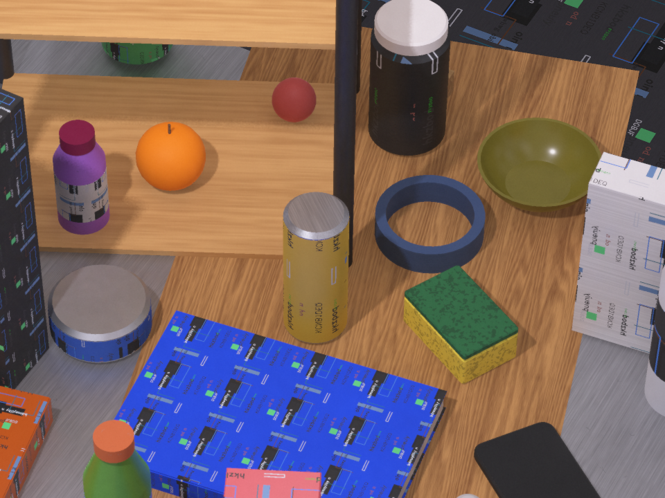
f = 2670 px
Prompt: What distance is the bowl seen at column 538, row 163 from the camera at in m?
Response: ~2.35 m

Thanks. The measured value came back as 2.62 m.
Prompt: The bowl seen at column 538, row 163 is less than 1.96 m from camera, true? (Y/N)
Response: N

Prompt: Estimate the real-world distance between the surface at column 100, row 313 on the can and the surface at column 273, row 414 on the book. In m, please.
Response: ~0.19 m

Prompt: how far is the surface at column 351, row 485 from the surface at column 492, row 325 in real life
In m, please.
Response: ~0.22 m

